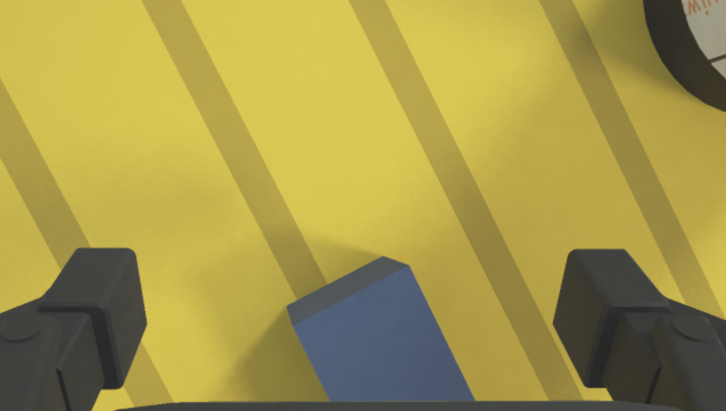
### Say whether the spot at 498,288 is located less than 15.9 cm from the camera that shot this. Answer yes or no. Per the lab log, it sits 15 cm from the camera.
Yes.

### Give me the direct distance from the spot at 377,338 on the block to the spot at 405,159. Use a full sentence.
Taking depth into account, the spot at 377,338 on the block and the spot at 405,159 are 4.6 cm apart.

